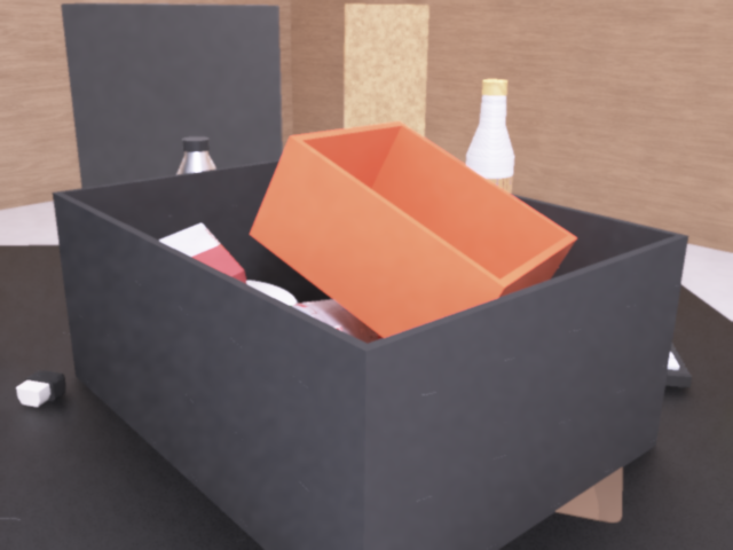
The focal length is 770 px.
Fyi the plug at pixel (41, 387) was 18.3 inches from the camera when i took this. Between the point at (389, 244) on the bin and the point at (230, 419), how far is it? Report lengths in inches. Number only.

4.2

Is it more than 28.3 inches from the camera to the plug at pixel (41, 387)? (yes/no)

No

